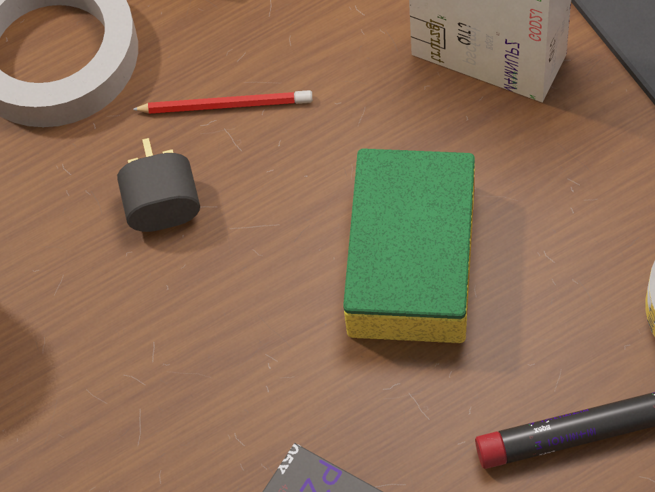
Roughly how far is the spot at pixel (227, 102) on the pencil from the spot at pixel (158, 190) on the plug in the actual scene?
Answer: 3.5 inches.
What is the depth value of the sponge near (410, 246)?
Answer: 42.6 inches.
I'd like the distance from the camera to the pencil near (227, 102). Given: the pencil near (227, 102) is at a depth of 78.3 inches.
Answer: 78.3 inches.
